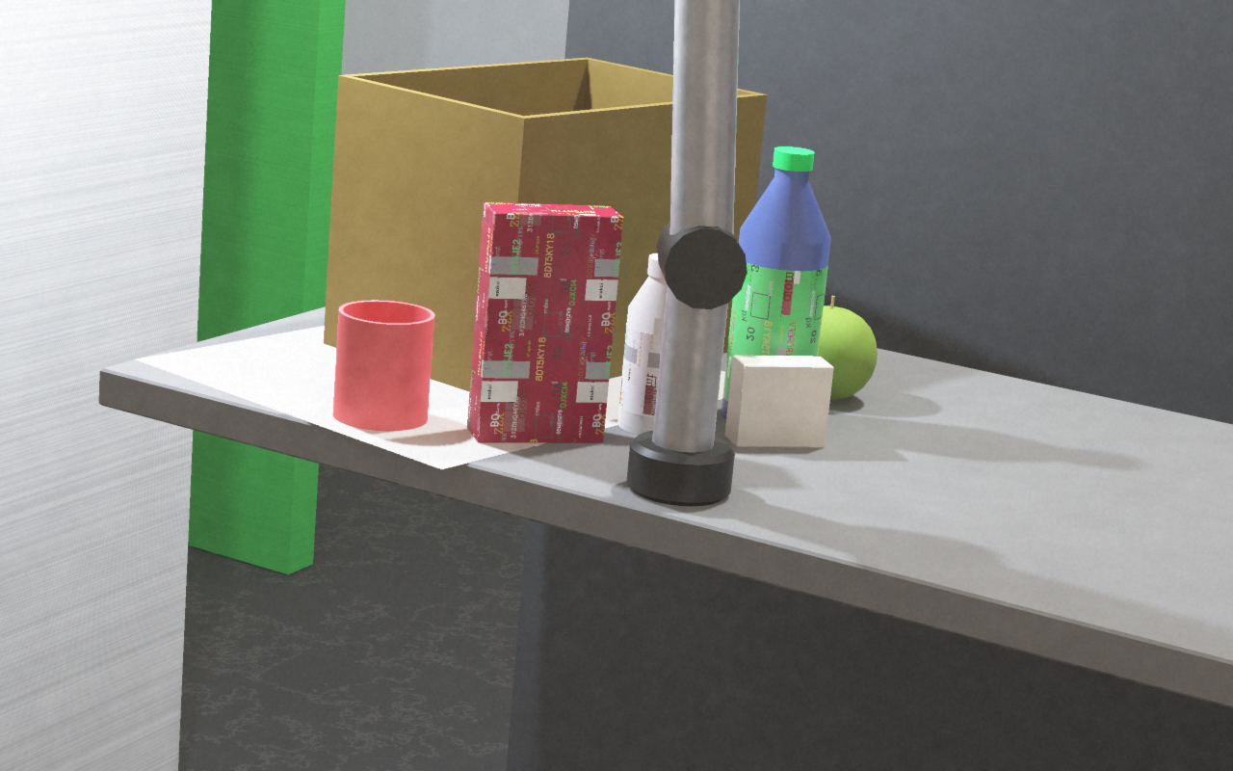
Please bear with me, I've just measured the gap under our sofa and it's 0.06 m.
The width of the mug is 0.07 m.
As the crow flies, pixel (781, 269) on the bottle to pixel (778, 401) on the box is 0.1 m.
